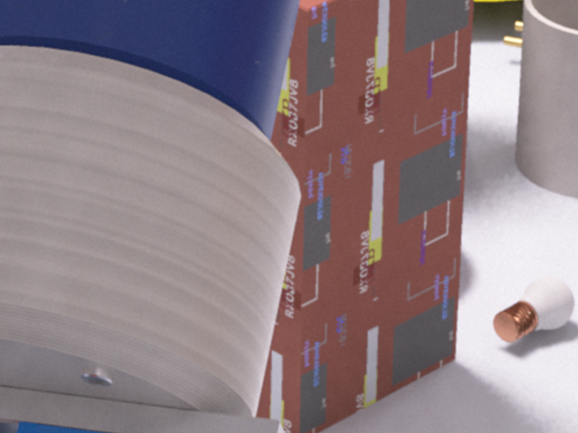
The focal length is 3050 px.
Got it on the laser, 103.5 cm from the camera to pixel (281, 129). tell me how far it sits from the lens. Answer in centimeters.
103.5 cm
